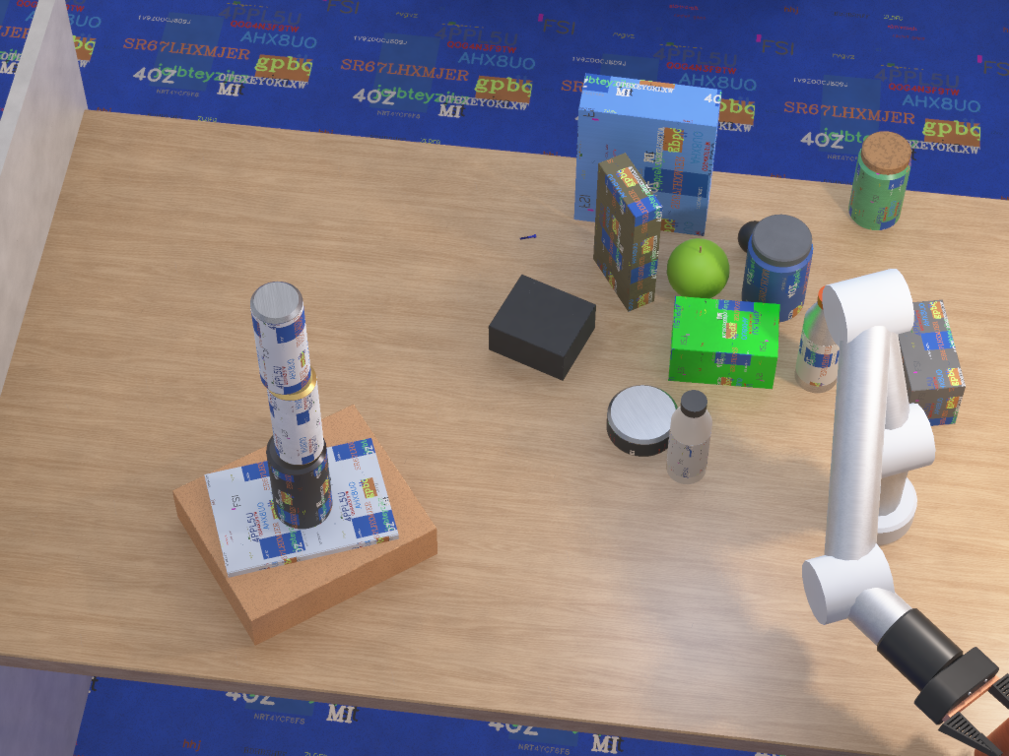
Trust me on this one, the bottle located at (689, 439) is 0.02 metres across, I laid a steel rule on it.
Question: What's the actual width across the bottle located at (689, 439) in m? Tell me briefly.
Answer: 0.02 metres

